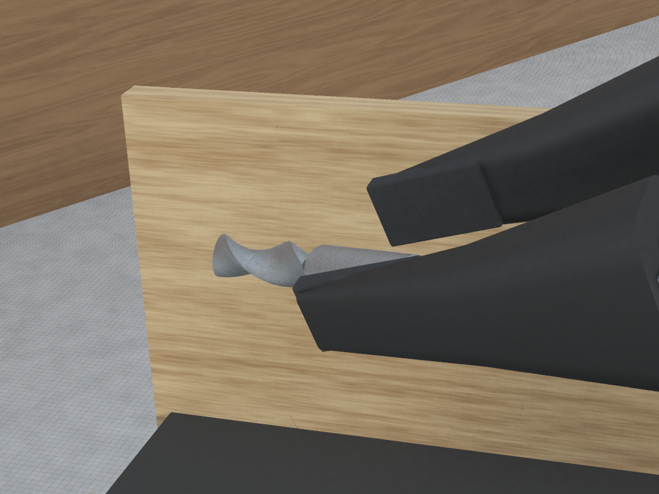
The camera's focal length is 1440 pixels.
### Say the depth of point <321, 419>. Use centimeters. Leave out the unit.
95.8

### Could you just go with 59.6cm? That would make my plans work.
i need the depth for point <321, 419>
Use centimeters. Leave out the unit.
95.8

